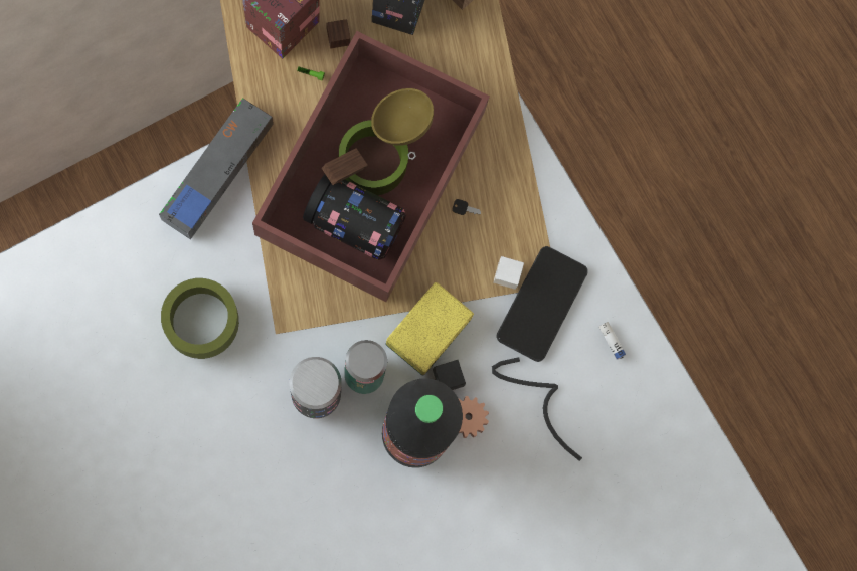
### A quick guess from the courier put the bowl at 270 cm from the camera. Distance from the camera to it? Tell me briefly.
It's 218 cm away.

